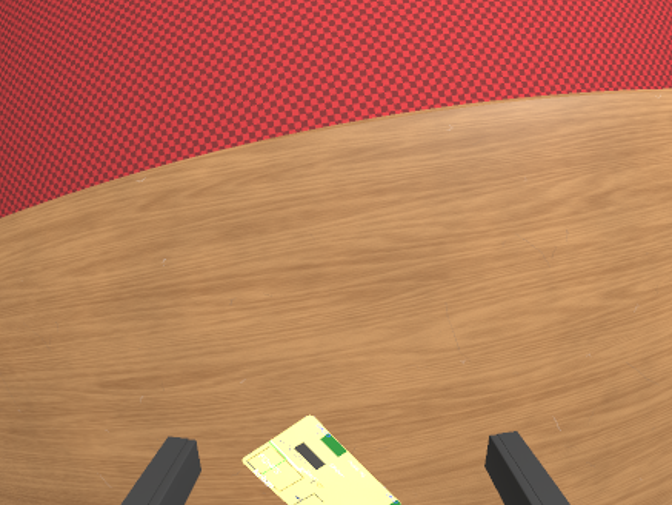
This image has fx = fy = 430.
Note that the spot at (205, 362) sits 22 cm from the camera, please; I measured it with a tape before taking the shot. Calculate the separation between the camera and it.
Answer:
22 cm
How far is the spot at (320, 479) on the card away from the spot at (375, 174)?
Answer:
17.5 cm
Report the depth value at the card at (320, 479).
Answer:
22.8 cm
